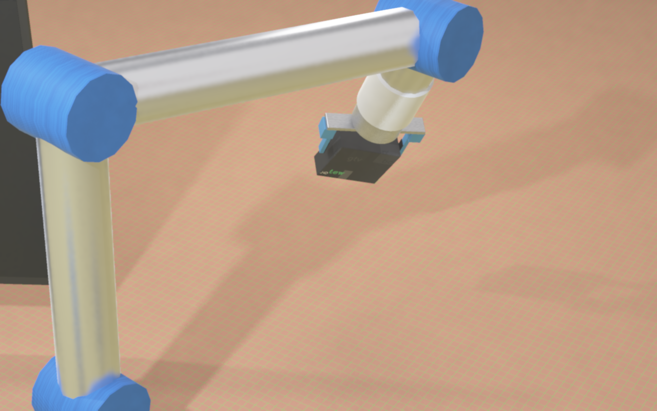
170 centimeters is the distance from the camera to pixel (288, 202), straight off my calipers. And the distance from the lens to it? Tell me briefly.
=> The depth at pixel (288, 202) is 170 centimeters.
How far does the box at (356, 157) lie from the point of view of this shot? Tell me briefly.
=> The box at (356, 157) sits 142.1 centimeters from the camera.
